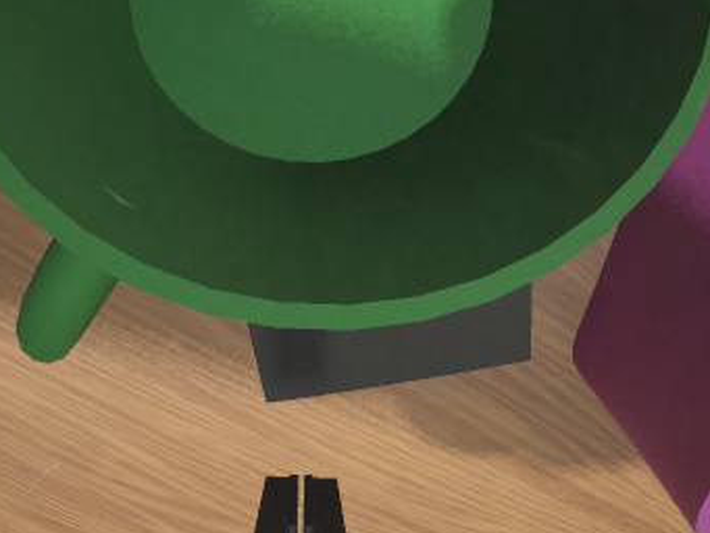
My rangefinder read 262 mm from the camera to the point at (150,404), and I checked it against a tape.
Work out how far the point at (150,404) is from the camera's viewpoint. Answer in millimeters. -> 262 mm
